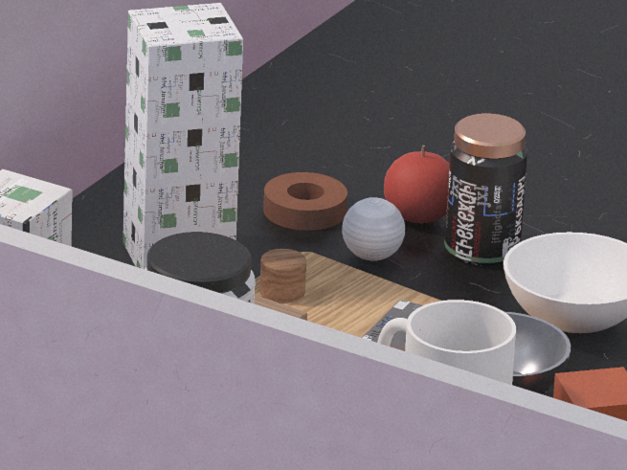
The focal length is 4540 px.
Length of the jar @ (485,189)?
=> around 13 centimetres
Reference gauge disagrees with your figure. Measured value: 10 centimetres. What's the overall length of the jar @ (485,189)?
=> 10 centimetres
